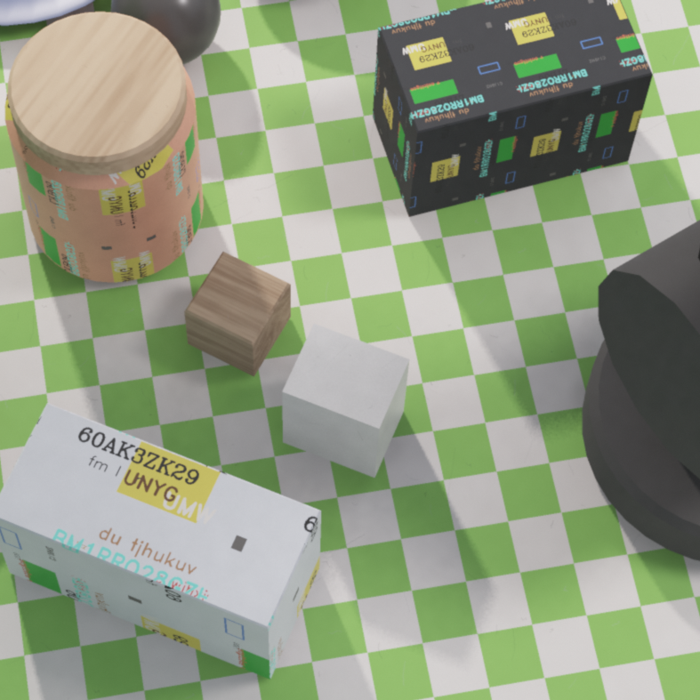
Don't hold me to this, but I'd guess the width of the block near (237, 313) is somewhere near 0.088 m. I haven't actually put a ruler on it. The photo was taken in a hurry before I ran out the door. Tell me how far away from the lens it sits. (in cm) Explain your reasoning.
Actual size: about 4.7 cm
Opposite edges: (196, 292), (279, 334)
Size in the image = sqrt((279 - 196)^2 + (334 - 292)^2) = 93 px
Focal length: about 2050 px
Distance from the camera = focal length * actual size / size in the image = 2050 * 4.7 / 93 = 103.6 cm
